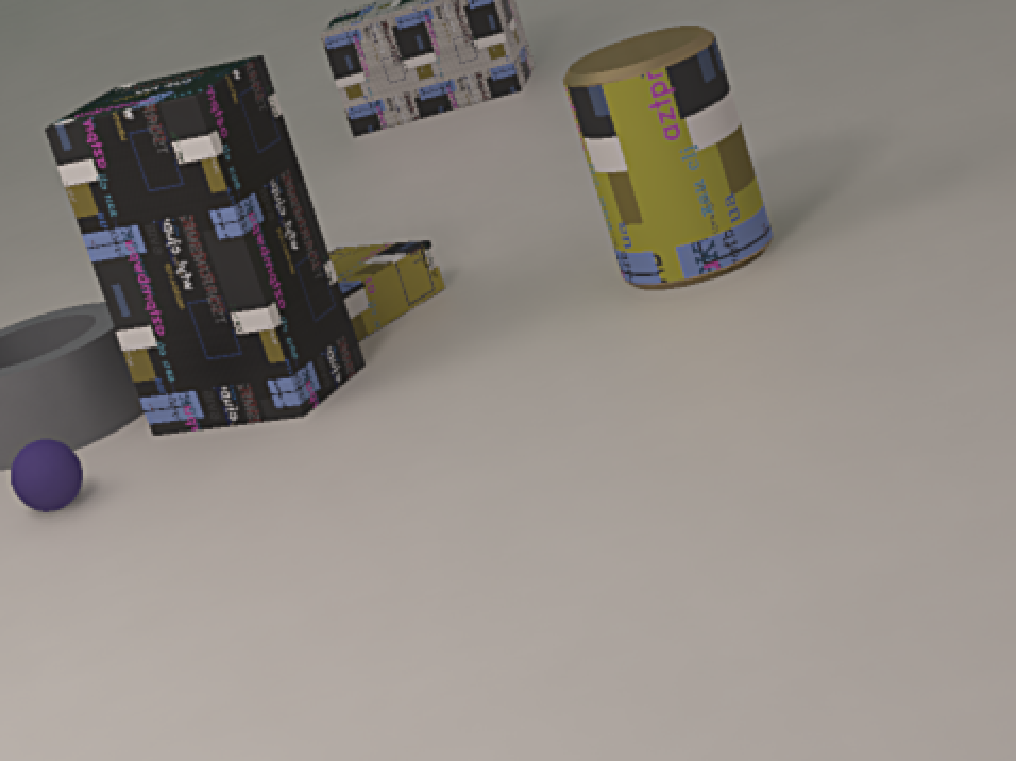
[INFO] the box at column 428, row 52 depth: 1.89 m
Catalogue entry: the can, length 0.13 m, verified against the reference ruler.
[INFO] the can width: 0.08 m
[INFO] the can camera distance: 1.41 m
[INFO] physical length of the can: 0.13 m
